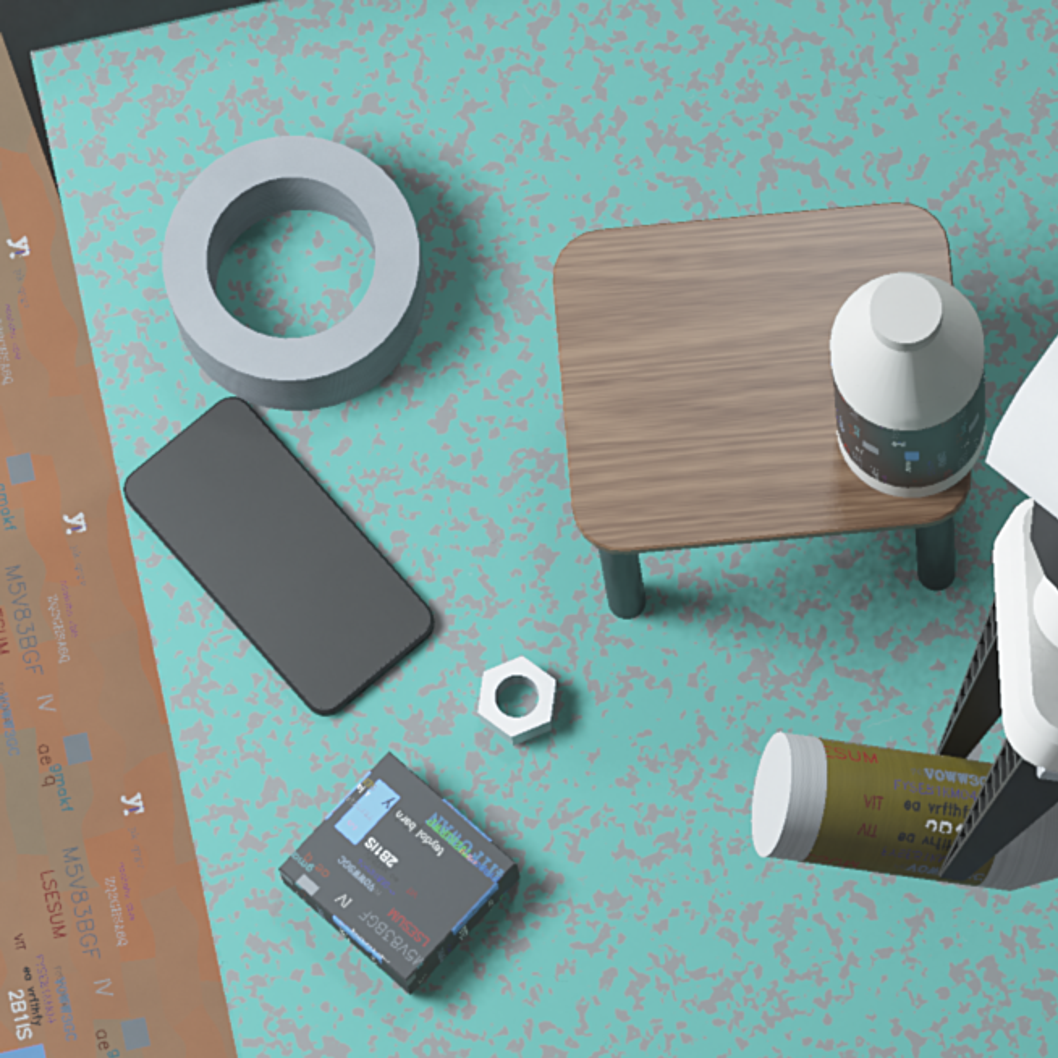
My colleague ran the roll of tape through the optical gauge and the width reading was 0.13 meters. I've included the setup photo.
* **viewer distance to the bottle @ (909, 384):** 4.1 meters
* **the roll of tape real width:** 0.13 meters
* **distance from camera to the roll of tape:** 4.41 meters
